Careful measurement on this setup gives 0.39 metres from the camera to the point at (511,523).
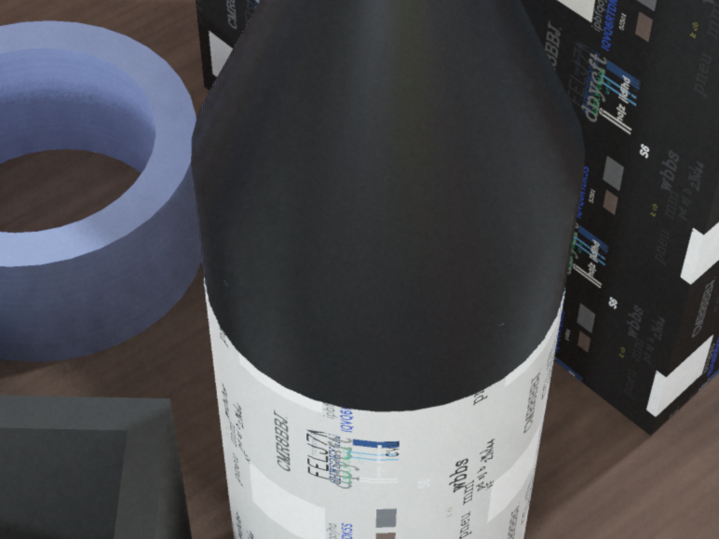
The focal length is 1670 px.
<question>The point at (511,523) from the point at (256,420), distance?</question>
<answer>I get 0.08 metres.</answer>
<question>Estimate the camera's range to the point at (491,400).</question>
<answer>0.33 metres.</answer>
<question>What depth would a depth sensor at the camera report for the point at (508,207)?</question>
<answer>That's 0.29 metres.</answer>
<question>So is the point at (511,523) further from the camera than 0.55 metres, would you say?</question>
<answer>No.</answer>
